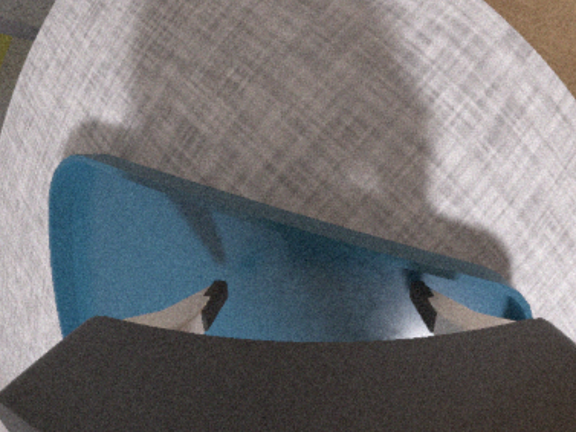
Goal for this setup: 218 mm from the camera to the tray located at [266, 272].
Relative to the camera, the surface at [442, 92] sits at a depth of 112 mm.
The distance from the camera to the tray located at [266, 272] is 145 mm.
